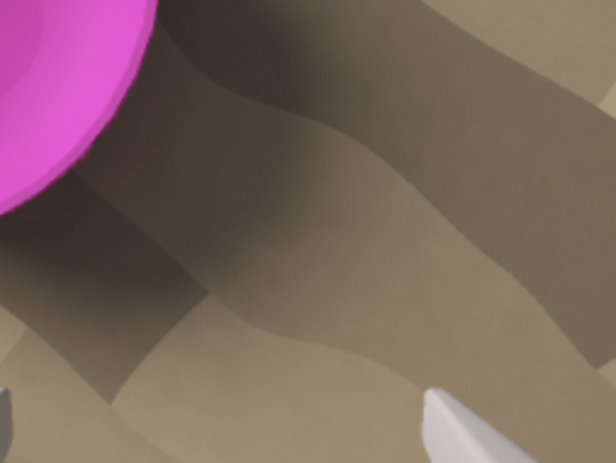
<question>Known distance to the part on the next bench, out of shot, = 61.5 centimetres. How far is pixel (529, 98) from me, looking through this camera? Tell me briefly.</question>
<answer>Roughly 27.7 centimetres.</answer>
